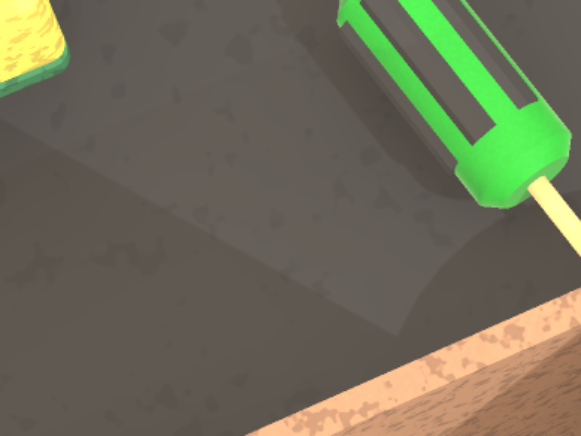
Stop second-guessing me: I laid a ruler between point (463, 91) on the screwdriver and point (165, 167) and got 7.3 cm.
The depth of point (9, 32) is 55.5 cm.
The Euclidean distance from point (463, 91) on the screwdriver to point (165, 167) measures 7.3 cm.
